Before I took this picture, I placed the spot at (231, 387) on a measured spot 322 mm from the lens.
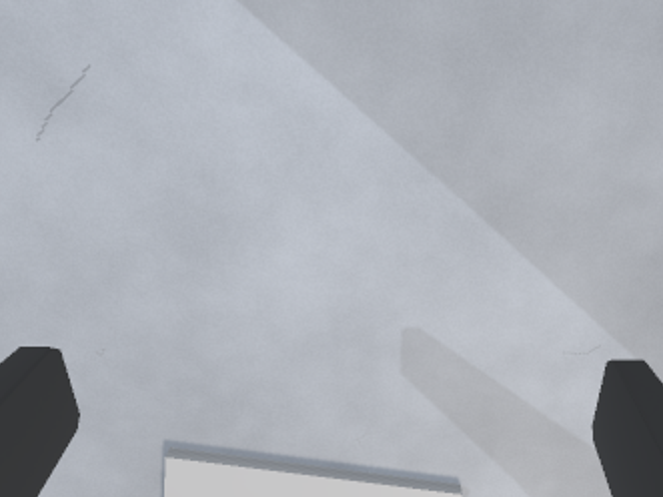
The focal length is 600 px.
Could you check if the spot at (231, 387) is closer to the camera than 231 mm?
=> no
